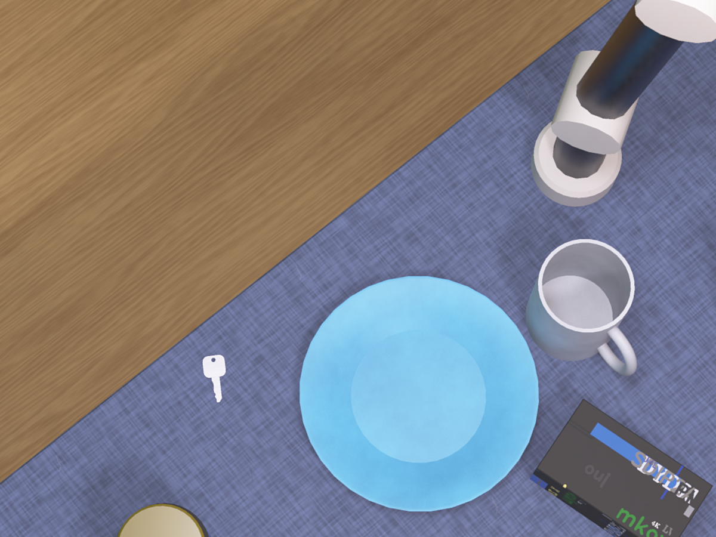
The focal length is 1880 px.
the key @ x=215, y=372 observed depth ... 1.62 meters
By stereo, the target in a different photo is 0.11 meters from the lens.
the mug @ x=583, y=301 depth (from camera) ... 1.63 meters
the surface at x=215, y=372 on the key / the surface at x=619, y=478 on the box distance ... 0.36 meters
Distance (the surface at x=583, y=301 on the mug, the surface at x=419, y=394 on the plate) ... 0.17 meters
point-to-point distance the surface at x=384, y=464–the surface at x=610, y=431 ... 0.19 meters
